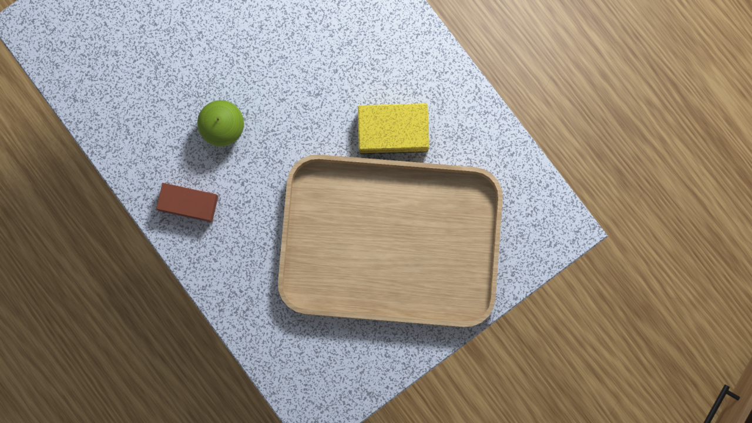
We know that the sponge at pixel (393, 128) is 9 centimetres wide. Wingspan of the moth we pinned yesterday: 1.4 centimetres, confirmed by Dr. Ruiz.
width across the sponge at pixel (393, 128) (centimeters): 9
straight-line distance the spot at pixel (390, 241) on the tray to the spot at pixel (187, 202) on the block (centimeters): 38
